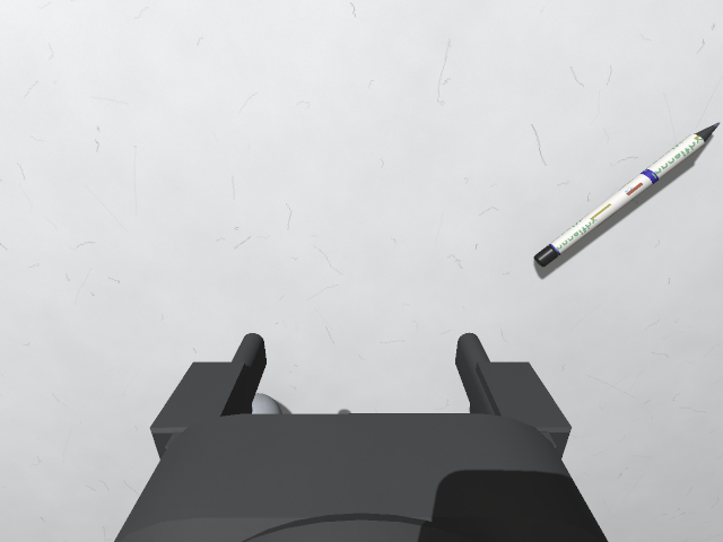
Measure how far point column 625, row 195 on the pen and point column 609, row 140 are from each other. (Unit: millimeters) 31
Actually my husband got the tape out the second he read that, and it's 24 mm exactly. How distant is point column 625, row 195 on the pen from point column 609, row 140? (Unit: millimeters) 24
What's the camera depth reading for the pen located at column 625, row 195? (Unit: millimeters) 153
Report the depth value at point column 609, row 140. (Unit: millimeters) 150
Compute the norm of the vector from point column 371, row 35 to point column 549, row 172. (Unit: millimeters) 91
